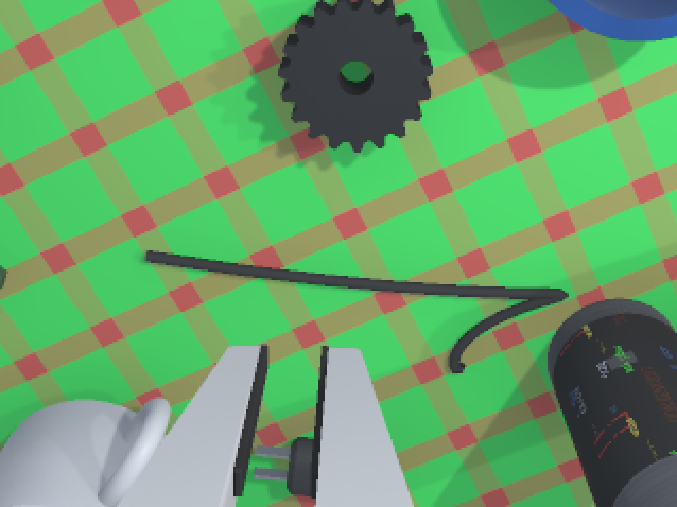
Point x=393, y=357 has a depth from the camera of 44.2 centimetres.
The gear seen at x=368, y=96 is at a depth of 36.6 centimetres.
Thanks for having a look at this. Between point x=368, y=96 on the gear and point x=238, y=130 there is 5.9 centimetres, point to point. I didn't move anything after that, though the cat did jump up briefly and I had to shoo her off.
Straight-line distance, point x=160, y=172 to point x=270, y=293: 6.9 centimetres.
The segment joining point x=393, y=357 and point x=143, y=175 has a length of 13.3 centimetres.
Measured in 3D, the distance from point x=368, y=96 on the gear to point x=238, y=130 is 5.9 centimetres.
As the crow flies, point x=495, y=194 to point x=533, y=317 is 6 centimetres.
